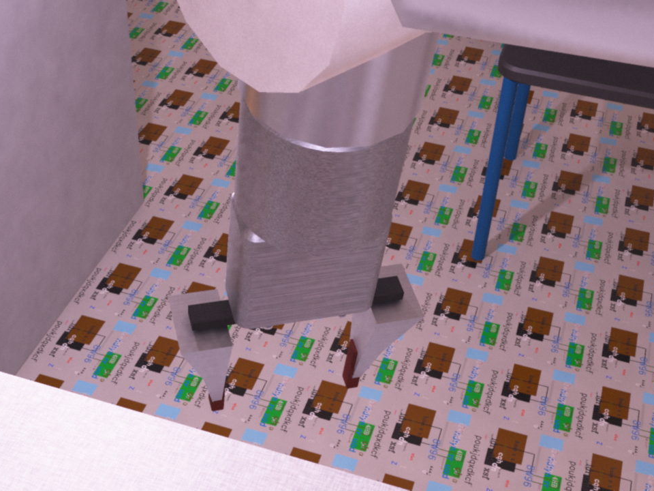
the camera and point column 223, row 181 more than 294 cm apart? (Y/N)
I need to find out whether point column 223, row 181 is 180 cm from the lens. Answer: N
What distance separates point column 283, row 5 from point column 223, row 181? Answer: around 203 cm
